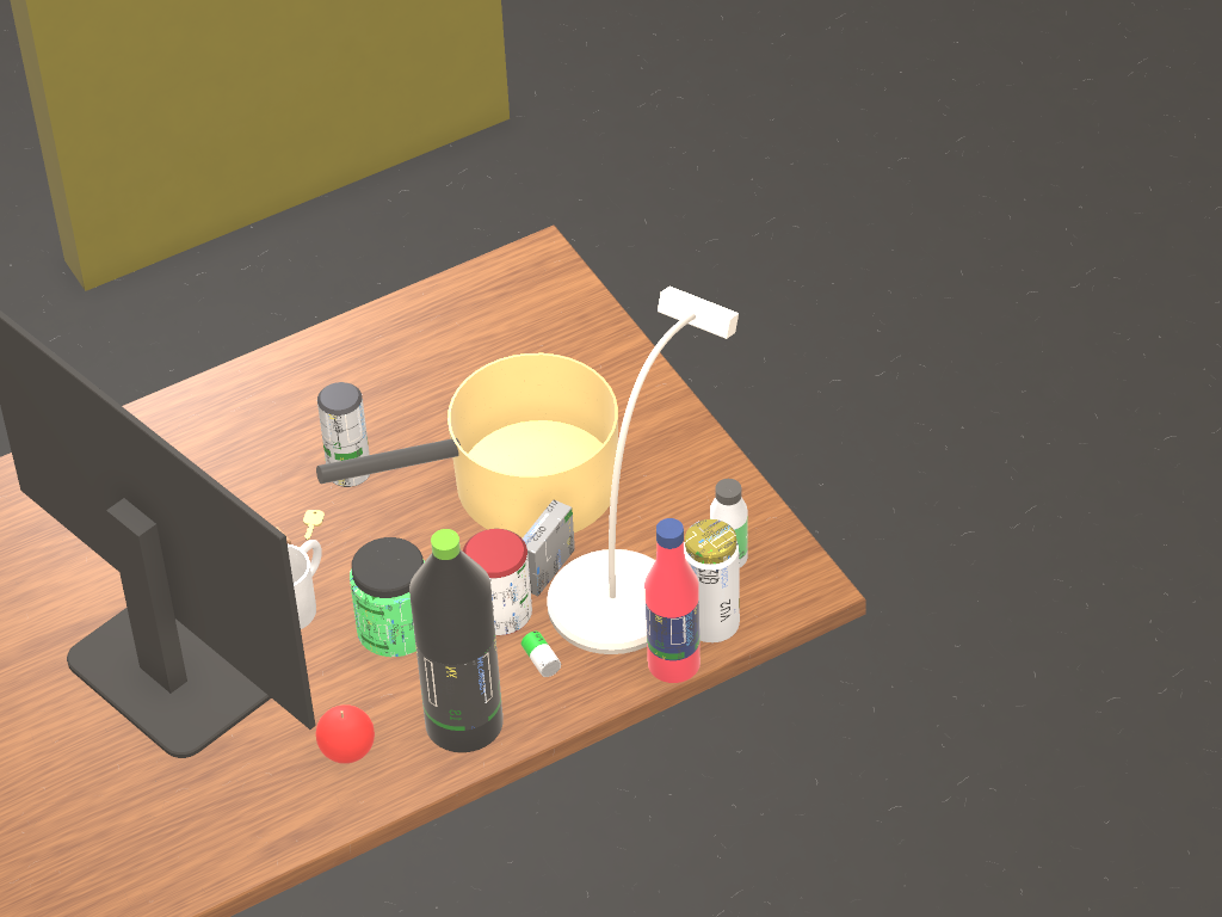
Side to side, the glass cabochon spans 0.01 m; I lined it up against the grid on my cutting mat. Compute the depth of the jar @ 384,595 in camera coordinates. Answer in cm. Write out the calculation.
Actual size ≈ 6.5 cm
Opposite edges: (353, 593), (410, 598)
Apparent size = sqrt((410 - 353)^2 + (598 - 593)^2) = 57 px
Focal length ≈ 3440 px
Depth = focal length * actual size / apparent size = 3440 * 6.5 / 57 = 392.3 cm
